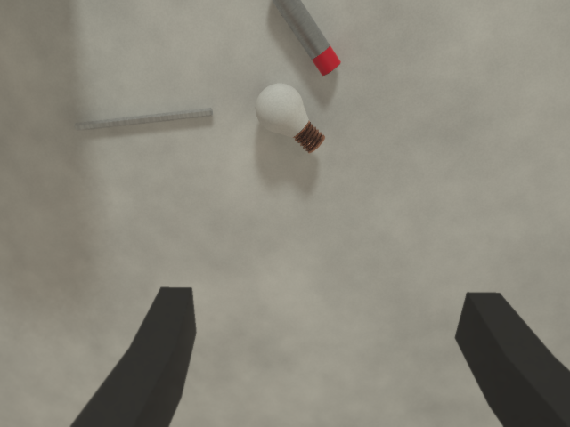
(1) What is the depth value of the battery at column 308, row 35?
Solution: 20 cm
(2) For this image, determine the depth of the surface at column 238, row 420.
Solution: 33 cm
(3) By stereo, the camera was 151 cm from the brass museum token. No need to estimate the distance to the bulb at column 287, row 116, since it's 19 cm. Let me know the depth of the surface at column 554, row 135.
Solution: 21 cm
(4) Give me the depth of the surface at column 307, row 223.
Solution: 24 cm
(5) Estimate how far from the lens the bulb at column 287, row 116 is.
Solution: 19 cm
